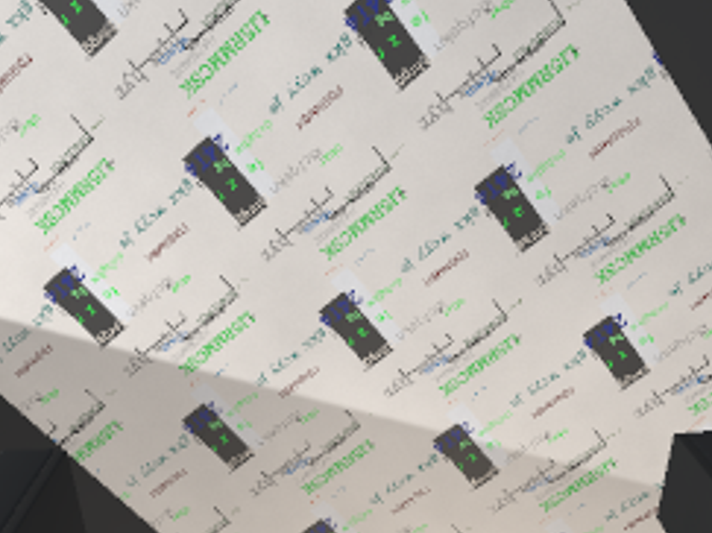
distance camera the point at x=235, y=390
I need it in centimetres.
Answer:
22
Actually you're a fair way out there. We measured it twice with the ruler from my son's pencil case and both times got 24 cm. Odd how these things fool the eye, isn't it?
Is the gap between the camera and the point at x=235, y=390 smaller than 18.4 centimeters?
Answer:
No
